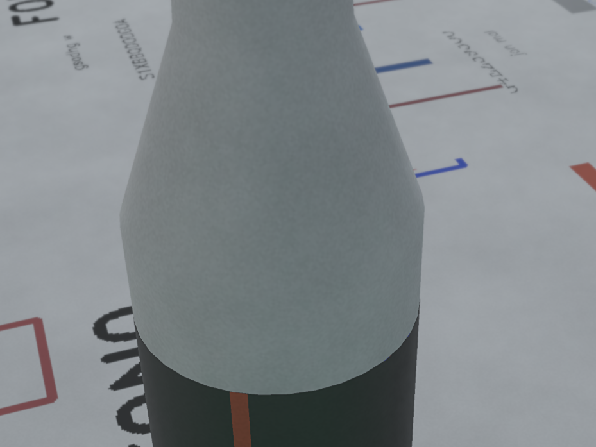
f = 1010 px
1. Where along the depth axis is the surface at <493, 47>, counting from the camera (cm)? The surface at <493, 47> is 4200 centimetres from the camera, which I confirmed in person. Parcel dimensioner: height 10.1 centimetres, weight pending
4200 centimetres can't be right. It looks like about 58.1 centimetres.
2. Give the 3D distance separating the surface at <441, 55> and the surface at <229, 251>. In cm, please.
42.2 centimetres
